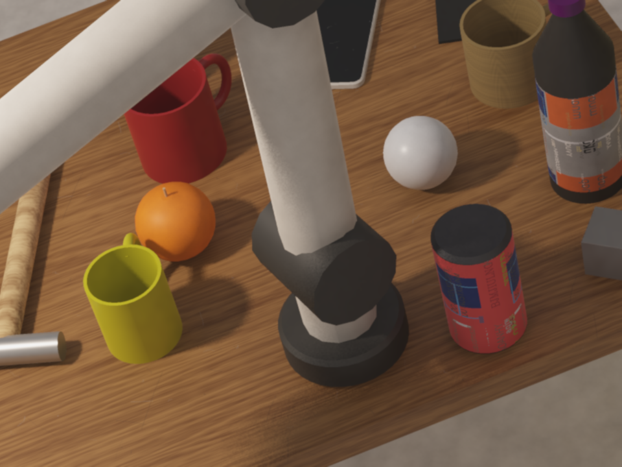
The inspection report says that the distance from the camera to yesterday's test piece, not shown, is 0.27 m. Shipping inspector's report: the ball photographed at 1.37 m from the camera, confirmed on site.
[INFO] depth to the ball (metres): 1.37
